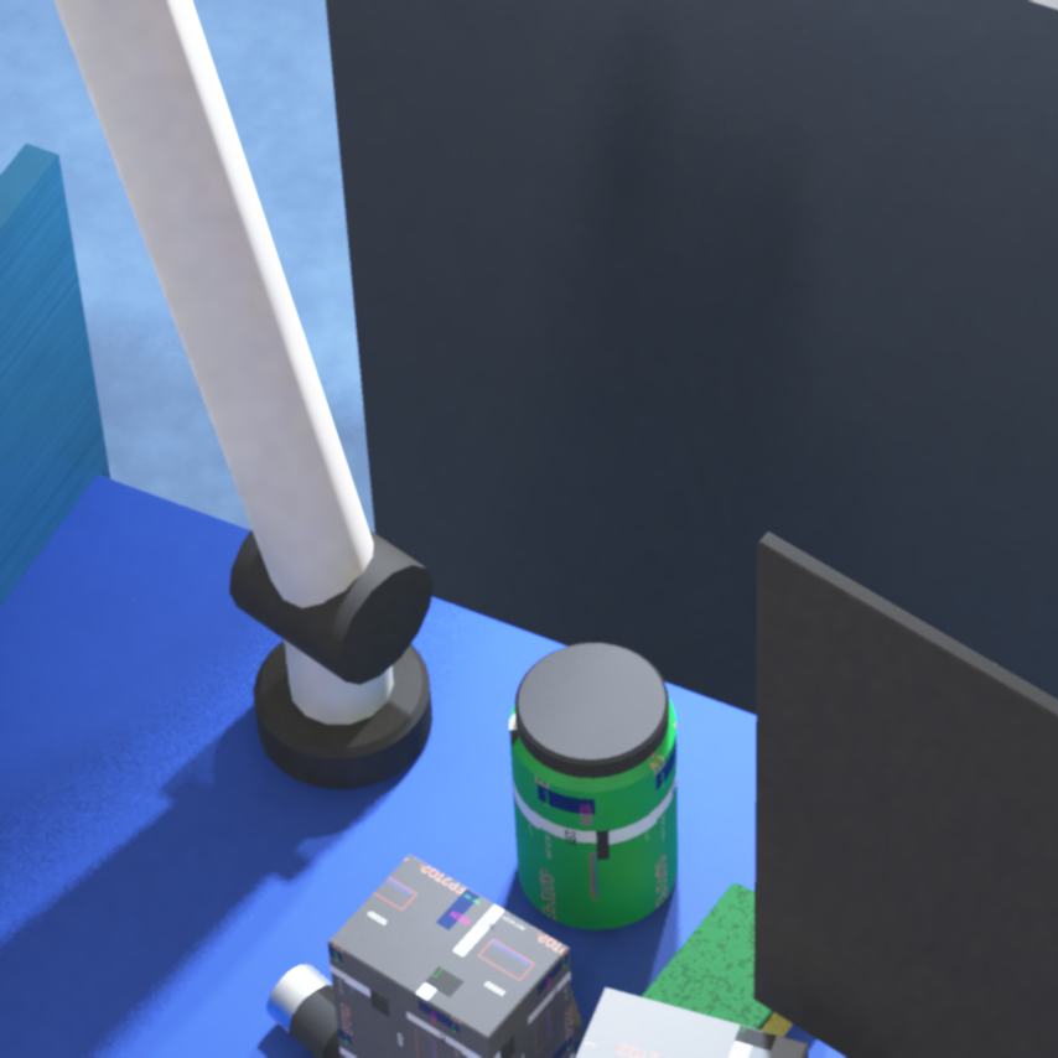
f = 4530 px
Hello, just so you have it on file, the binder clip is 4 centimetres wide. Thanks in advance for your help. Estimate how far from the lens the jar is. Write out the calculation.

True span ≈ 8.2 cm
Endpoints: (513, 788), (677, 784)
Apparent span = √((677 − 513)² + (788 − 784)²) = 164 px
Distance = focal length × true span / apparent span = 4530 × 8.2 / 164 = 226.5 cm
